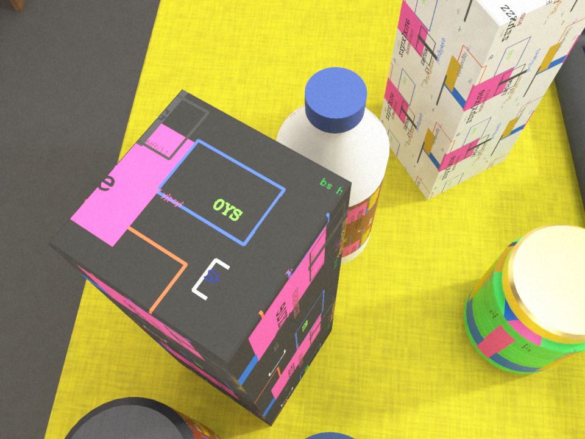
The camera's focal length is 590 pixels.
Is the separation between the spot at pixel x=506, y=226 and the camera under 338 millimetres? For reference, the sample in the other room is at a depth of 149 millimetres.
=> No.
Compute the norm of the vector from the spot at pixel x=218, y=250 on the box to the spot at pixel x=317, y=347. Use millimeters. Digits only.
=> 200
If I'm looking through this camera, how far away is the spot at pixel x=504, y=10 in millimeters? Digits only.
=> 270
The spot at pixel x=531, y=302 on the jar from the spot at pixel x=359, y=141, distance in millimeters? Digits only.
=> 122
